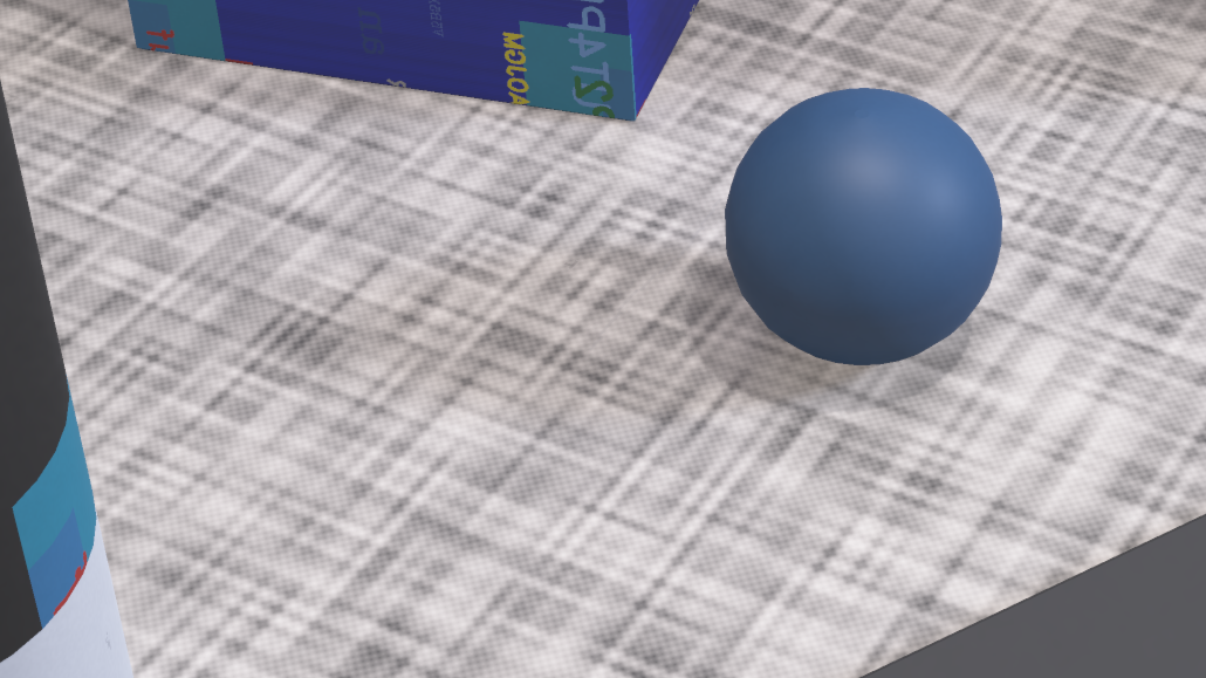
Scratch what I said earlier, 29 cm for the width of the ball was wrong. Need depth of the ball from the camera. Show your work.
Real size ≈ 4.2 cm
Opposite edges: (725, 226), (1001, 226)
Size in pixels = 1001 - 725 = 276 px
Focal length ≈ 3030 px
Depth = focal length * real size / size in pixels = 3030 * 4.2 / 276 = 46.1 cm
